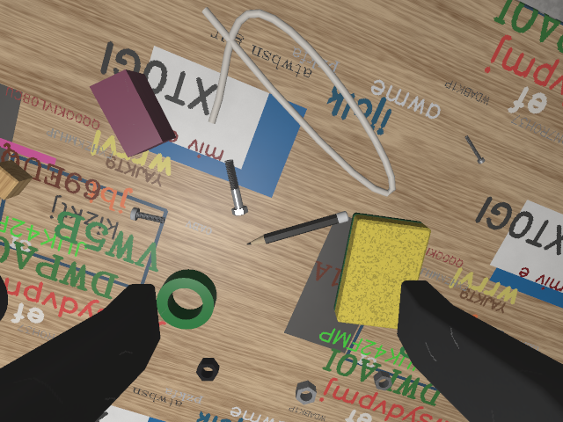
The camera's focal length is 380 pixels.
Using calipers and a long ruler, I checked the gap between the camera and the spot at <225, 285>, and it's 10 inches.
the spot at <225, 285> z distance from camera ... 10 inches
